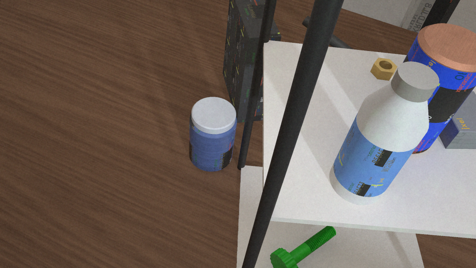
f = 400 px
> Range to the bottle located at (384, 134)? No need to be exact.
31 centimetres
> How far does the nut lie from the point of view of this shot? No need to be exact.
49 centimetres
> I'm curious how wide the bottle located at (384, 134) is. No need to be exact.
5 centimetres
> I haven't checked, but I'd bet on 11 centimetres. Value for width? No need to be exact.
5 centimetres
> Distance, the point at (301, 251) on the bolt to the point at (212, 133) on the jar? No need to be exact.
23 centimetres
